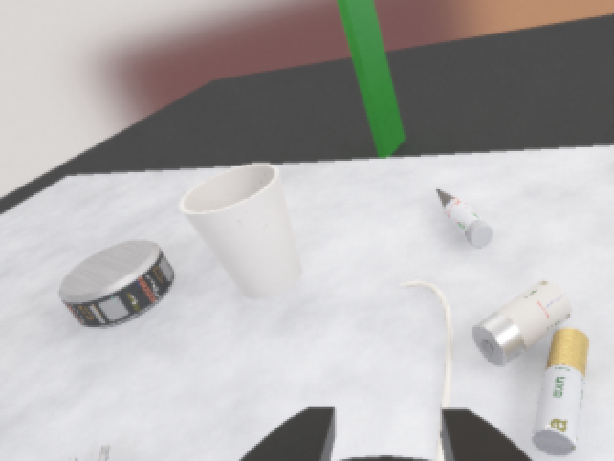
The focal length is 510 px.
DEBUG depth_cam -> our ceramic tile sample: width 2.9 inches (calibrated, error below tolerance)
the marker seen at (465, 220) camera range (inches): 14
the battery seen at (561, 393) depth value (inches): 8
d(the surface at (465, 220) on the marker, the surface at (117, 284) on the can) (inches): 11
